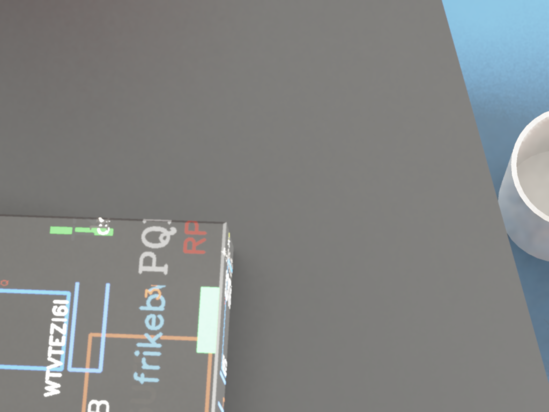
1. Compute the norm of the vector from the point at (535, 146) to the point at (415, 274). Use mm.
526
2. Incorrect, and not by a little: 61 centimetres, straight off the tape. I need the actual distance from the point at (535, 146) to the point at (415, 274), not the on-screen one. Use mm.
610
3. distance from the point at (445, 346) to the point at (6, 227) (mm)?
151
